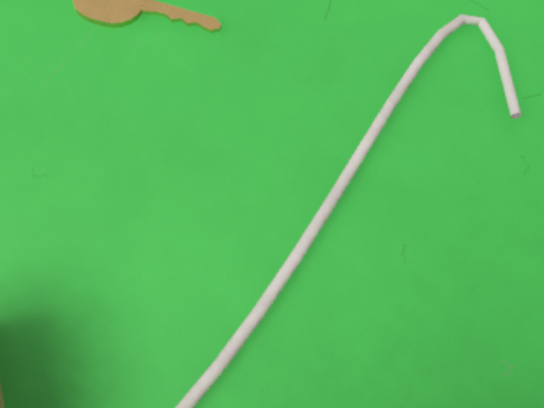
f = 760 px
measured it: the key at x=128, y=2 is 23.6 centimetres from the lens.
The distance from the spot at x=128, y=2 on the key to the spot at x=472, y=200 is 12.2 centimetres.
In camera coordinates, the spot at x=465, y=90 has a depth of 23.5 centimetres.
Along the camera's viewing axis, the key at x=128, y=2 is 23.6 centimetres out.
